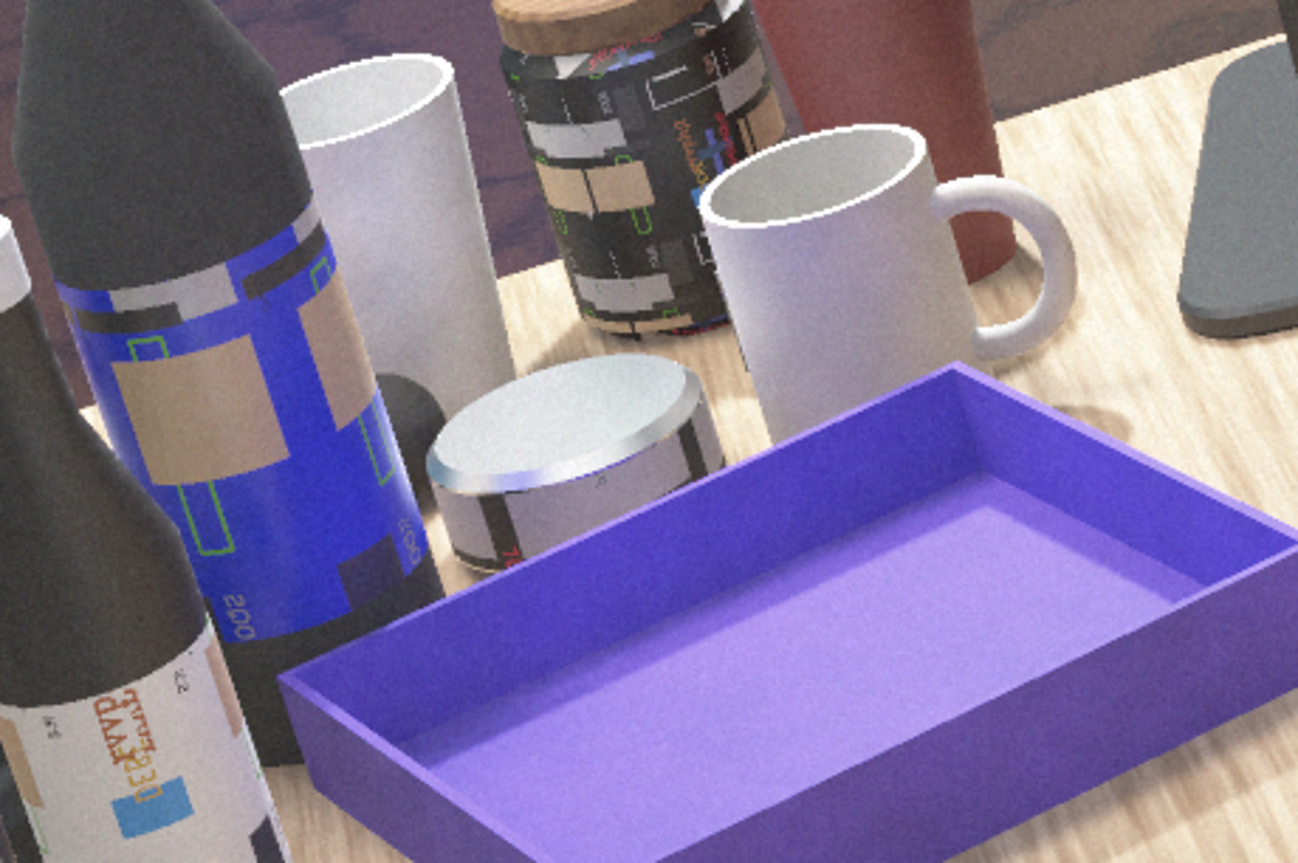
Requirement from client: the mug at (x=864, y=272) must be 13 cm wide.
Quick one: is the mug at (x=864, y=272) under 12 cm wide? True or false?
True
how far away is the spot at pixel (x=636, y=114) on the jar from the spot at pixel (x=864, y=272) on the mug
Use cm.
15 cm
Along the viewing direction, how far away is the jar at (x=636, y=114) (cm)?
220 cm
